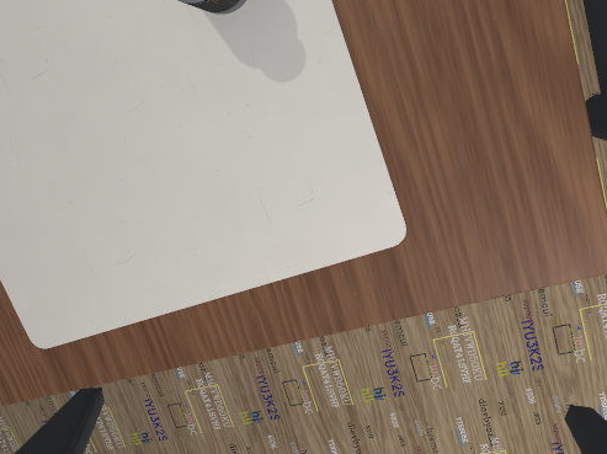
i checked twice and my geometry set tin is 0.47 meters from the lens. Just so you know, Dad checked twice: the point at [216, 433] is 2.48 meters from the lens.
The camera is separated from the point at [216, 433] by 2.48 meters.
